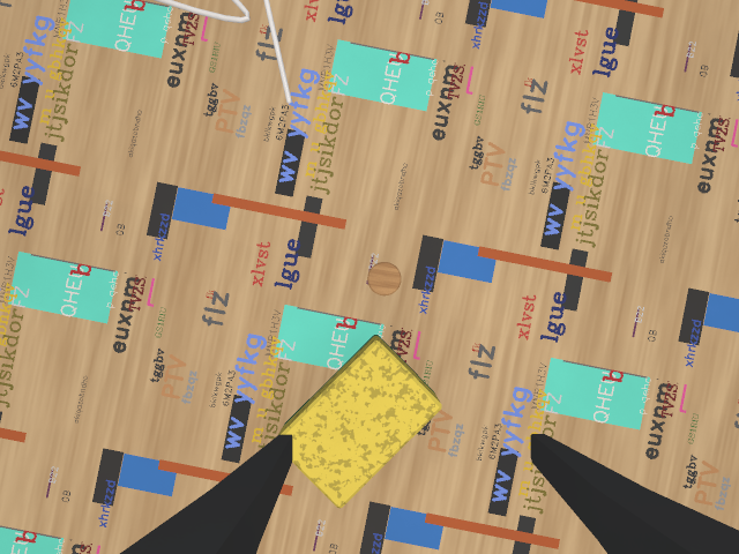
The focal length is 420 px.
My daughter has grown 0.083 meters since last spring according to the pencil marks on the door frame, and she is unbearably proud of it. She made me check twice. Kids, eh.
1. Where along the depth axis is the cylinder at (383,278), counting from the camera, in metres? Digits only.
0.251
